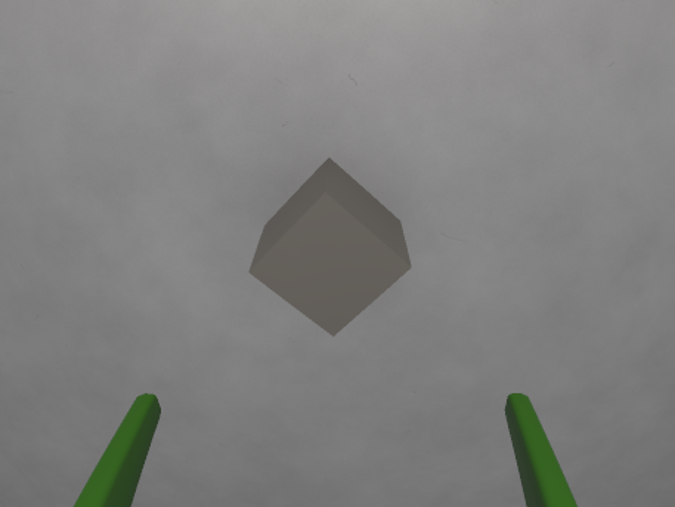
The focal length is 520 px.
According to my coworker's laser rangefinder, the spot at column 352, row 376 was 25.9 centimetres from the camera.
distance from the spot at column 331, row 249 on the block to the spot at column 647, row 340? Approximately 19.4 centimetres.
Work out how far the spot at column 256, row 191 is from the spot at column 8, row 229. Approximately 13.2 centimetres.
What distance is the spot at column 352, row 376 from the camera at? 25.9 centimetres.
